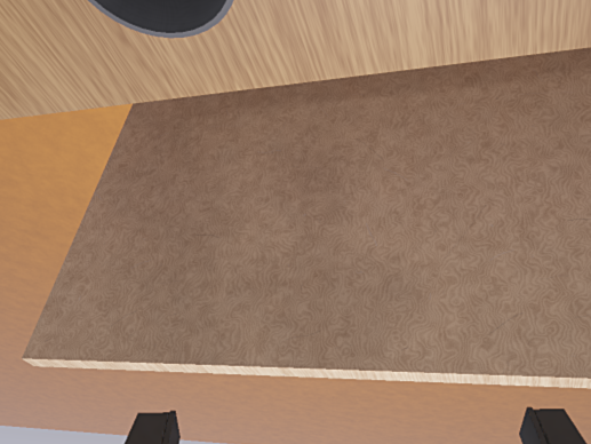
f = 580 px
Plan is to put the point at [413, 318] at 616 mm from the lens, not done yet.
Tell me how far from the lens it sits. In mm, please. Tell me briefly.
I'd say 483 mm.
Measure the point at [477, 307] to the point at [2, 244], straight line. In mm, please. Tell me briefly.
~2249 mm
